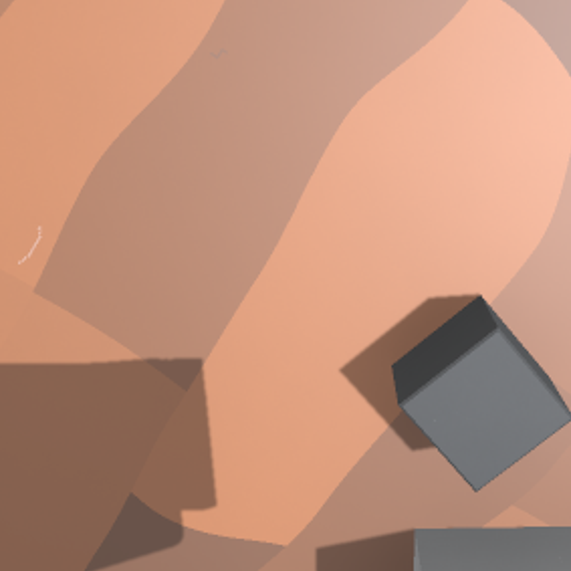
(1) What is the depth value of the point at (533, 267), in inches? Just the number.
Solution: 8.3
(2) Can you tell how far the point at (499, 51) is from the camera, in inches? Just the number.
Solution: 7.9
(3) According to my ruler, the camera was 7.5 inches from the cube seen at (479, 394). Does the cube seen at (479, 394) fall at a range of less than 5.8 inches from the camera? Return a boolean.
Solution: False
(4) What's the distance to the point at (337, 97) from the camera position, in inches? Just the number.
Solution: 8
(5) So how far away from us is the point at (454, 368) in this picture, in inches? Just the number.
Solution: 7.5
